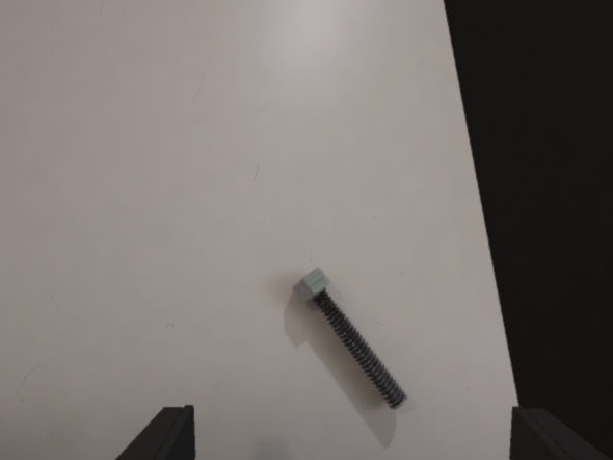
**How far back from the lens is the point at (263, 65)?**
19.7 cm

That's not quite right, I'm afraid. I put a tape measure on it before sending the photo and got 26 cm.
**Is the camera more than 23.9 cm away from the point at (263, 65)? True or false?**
true

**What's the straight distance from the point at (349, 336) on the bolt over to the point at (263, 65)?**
17.3 cm

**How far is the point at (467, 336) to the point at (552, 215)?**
61 cm

